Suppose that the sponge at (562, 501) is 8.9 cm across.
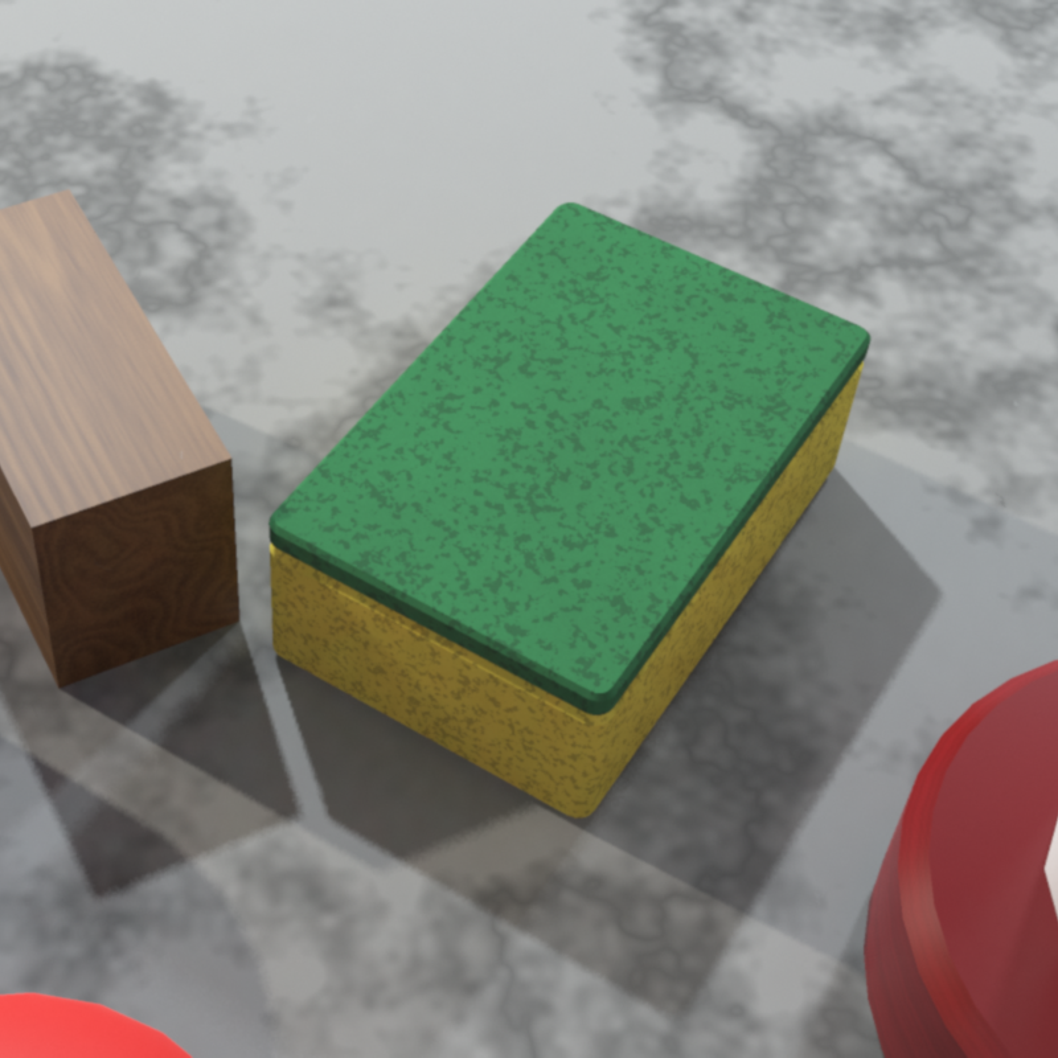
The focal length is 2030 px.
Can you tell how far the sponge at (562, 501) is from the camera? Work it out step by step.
Real span = 8.9 cm, as given
Endpoints: (402, 373), (736, 607)
Span in the image = sqrt((736 - 402)**2 + (607 - 373)**2) = 408 px
Depth = focal length * real span / span in the image = 2030 * 8.9 / 408 = 44.3 cm
